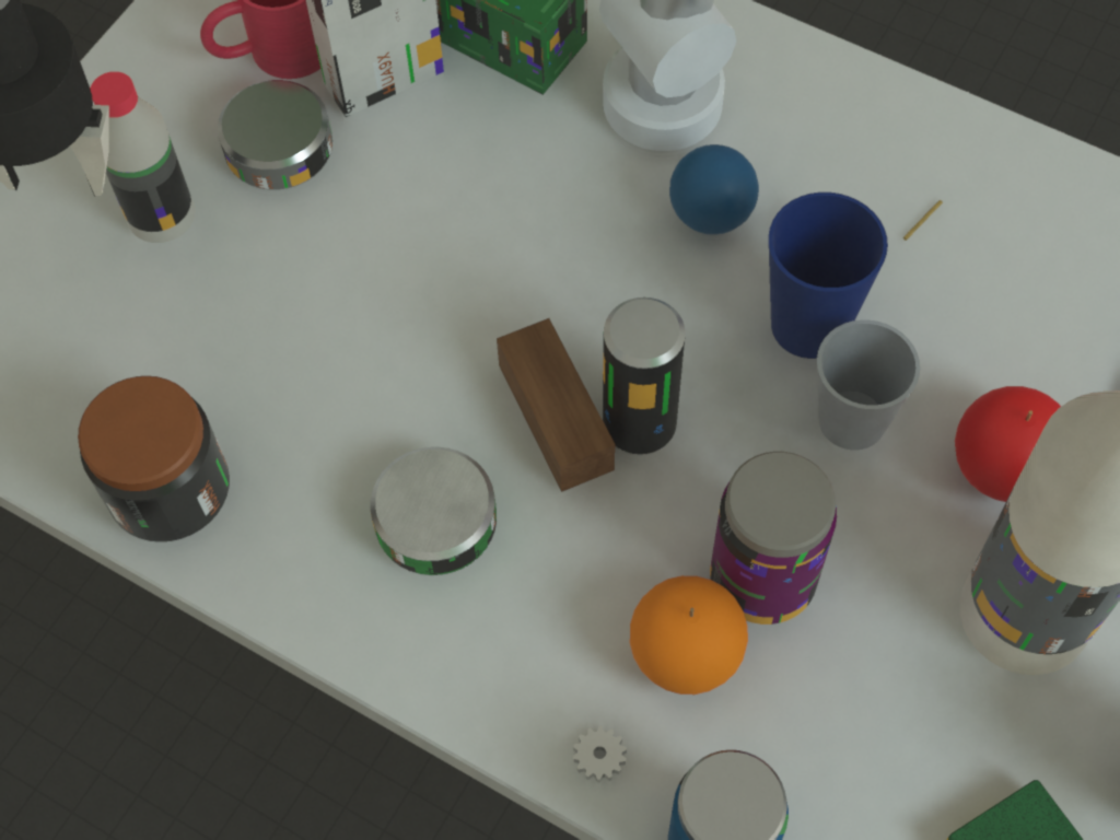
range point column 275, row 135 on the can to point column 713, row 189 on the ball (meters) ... 0.34
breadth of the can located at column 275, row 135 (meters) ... 0.08
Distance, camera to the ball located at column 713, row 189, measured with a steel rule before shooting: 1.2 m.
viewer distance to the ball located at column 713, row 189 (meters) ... 1.2
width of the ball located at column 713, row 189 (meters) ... 0.06
